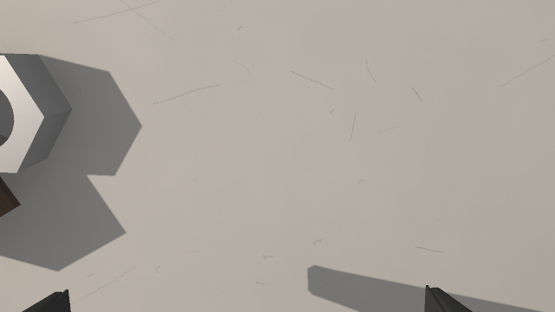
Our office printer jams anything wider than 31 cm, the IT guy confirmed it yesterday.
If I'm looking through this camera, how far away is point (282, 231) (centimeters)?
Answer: about 18.1 centimeters
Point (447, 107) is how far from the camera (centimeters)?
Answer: about 16.8 centimeters
